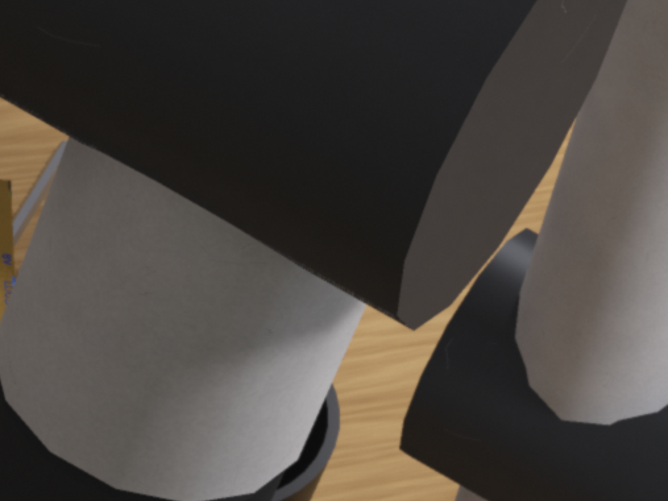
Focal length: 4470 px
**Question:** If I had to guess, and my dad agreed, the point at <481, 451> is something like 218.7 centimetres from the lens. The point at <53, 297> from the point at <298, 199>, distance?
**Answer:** ~5.5 centimetres

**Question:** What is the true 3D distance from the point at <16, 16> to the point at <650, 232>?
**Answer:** ~40.1 centimetres

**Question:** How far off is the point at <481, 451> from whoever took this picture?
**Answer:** ~99.9 centimetres

